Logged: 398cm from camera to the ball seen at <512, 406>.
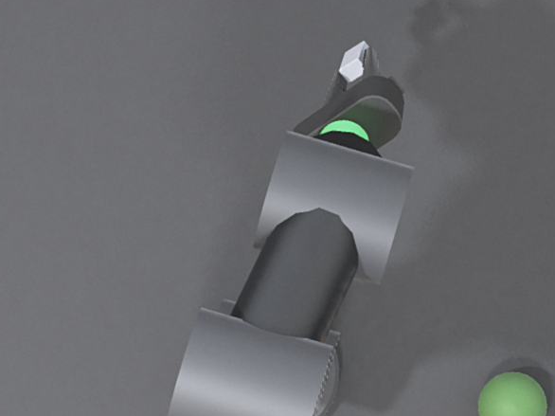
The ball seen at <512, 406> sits 398cm from the camera.
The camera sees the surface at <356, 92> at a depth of 368cm.
